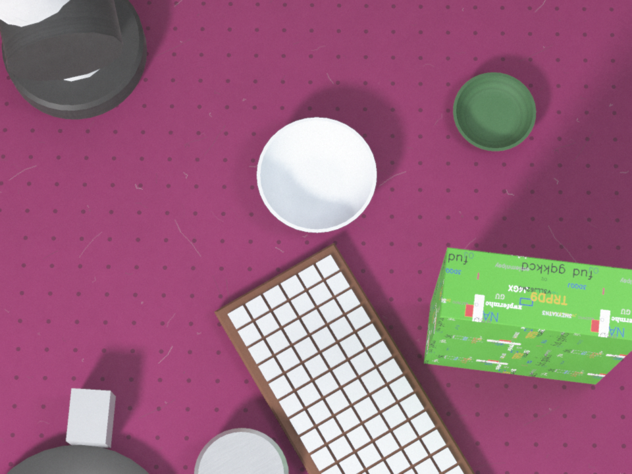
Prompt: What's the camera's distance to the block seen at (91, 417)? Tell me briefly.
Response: About 1.43 m.

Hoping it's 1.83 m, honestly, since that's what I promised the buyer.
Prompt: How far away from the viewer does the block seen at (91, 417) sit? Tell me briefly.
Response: Around 1.43 m.

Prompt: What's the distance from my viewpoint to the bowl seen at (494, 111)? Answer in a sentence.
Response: I'd say 1.53 m.

